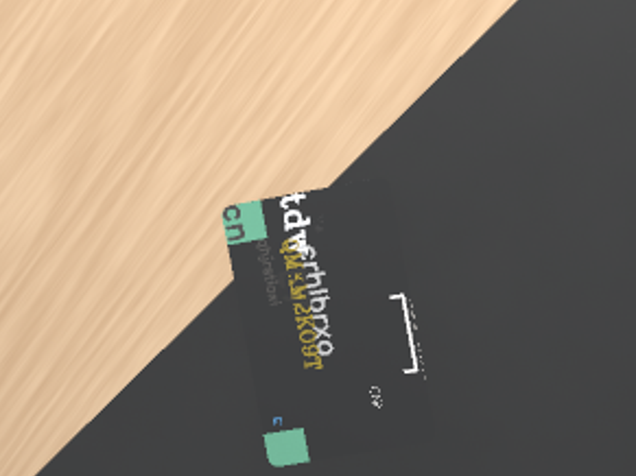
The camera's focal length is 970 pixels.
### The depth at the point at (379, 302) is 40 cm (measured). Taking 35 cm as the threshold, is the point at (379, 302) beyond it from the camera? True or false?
true

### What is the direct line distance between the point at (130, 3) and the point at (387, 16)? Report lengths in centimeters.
10

